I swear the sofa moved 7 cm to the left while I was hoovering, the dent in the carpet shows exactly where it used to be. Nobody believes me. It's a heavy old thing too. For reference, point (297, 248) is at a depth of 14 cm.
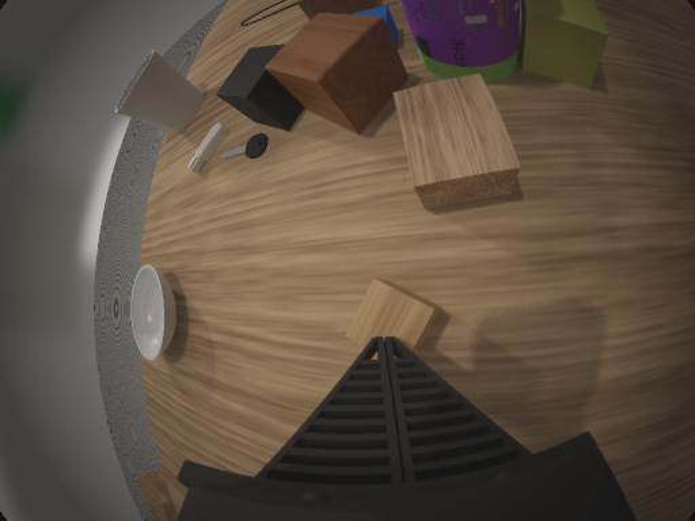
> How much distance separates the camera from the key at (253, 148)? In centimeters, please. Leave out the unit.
16
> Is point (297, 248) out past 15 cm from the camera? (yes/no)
No.
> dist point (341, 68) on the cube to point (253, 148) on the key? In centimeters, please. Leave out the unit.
9
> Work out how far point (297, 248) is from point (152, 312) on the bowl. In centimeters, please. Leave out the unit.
17
